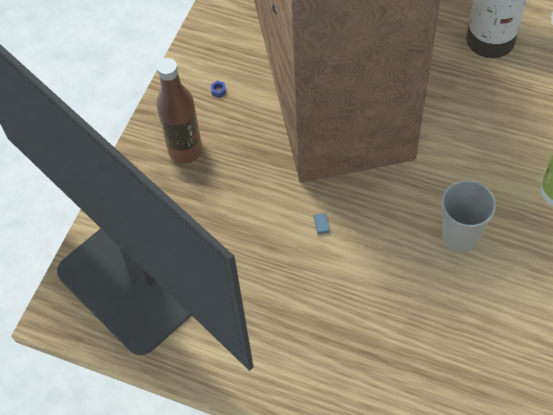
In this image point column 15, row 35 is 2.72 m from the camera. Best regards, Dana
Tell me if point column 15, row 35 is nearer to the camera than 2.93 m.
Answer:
yes
